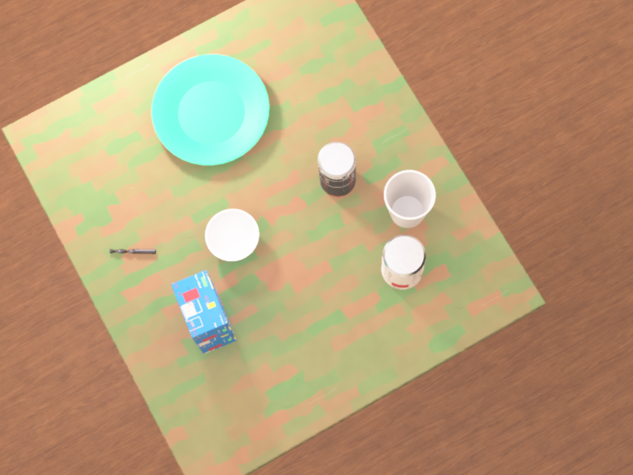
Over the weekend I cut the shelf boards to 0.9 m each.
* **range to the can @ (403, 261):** 2.14 m
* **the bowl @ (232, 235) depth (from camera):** 2.27 m
